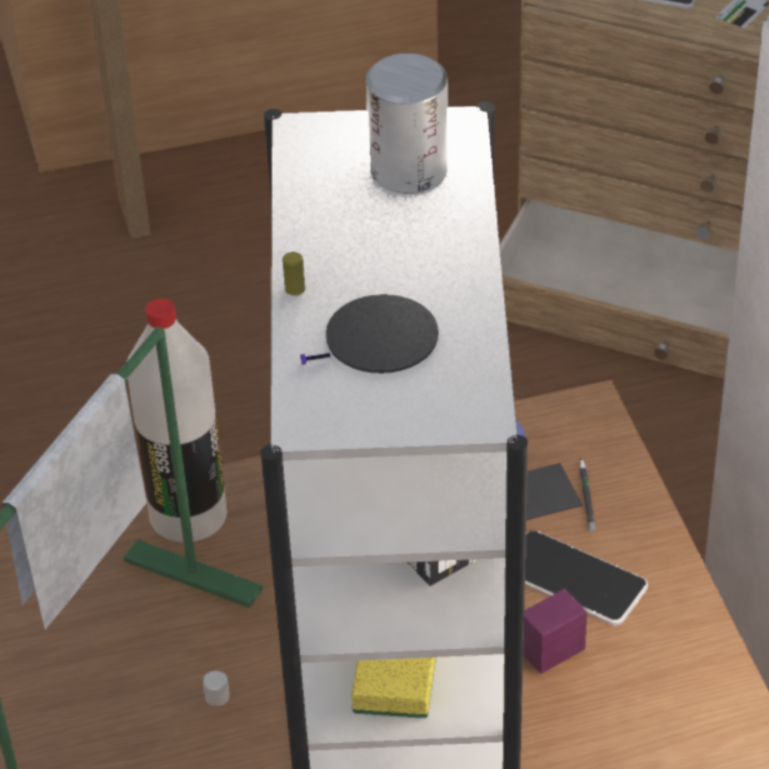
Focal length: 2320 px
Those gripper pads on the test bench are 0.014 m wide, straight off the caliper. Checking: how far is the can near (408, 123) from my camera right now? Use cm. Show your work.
True span: about 12.6 cm
Edge pixels: (406, 54), (408, 193)
Apparent span = sqrt((408 - 406)^2 + (193 - 54)^2) = 139 px
Distance = focal length * true span / apparent span = 2320 * 12.6 / 139 = 210.3 cm
